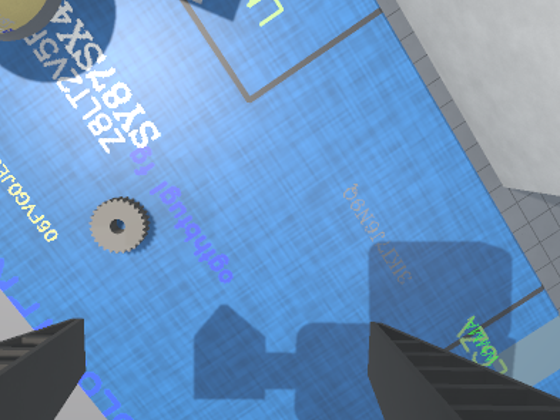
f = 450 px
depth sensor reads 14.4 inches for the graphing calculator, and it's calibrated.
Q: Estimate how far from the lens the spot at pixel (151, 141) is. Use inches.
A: Around 9.8 inches
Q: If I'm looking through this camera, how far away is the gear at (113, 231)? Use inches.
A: Around 9.6 inches
